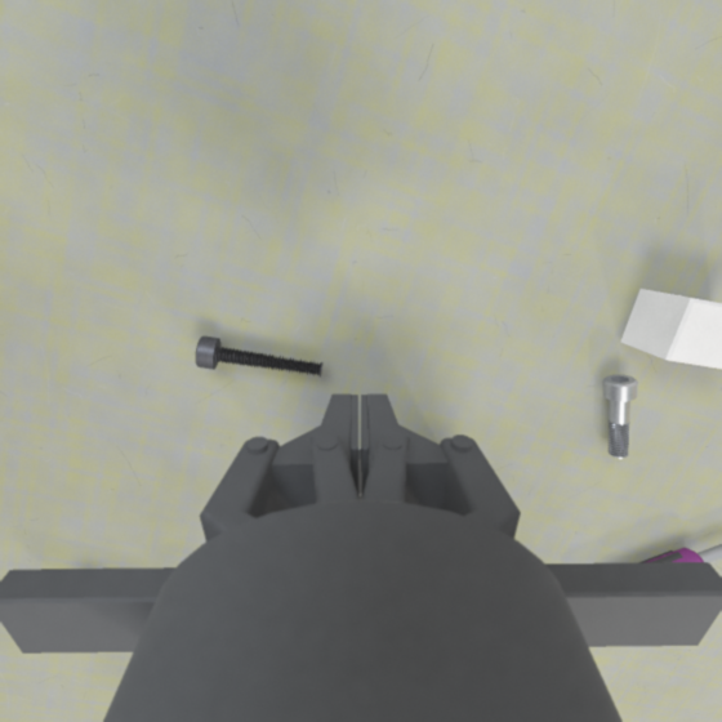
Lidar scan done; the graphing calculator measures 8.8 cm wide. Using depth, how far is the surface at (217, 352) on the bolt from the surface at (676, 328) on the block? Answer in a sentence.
The direct distance between the surface at (217, 352) on the bolt and the surface at (676, 328) on the block works out to 20.8 cm.

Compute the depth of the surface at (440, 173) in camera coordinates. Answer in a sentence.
The depth at the surface at (440, 173) is 18.5 cm.

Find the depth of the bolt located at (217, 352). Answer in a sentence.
The distance between the lens and the bolt located at (217, 352) is 19.1 cm.

